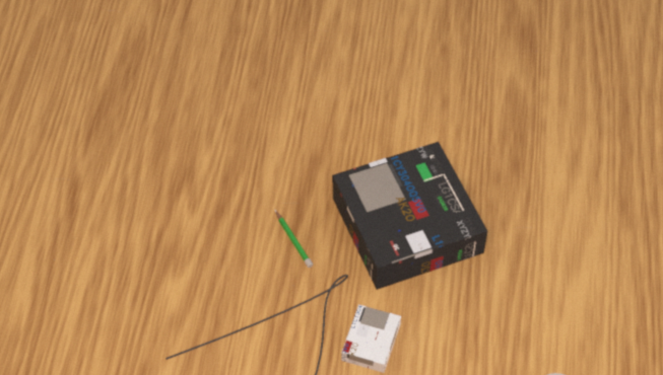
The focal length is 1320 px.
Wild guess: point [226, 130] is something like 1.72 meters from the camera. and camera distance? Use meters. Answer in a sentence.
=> I'd say 2.24 meters.
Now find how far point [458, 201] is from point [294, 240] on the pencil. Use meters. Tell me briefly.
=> 0.27 meters
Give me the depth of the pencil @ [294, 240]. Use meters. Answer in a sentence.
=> I'd say 2.1 meters.
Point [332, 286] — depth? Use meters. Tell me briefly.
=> Estimated at 2.06 meters.
